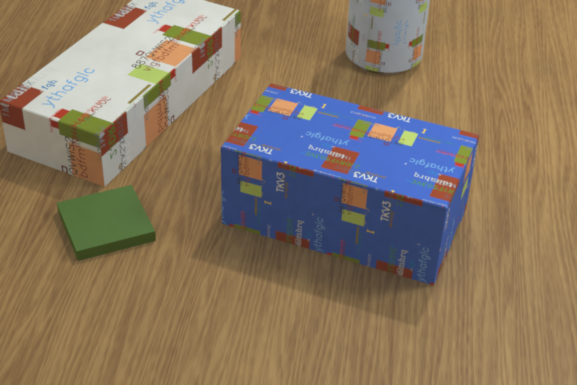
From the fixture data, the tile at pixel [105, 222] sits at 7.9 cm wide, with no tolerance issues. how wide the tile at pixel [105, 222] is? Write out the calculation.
Physical span = 7.9 cm (from the question)
So the width is 7.9 cm.
